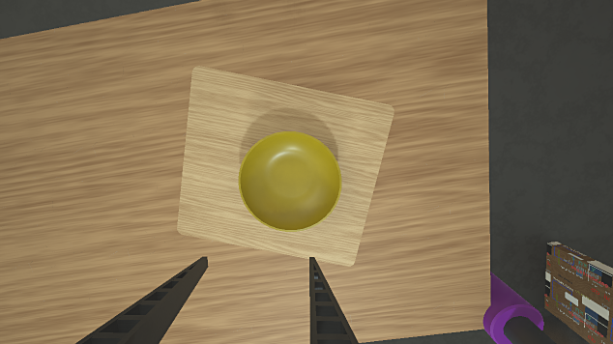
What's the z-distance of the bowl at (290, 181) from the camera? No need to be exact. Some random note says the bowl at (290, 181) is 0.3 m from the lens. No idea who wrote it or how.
Roughly 0.38 m.
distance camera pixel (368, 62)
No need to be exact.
Roughly 0.35 m.
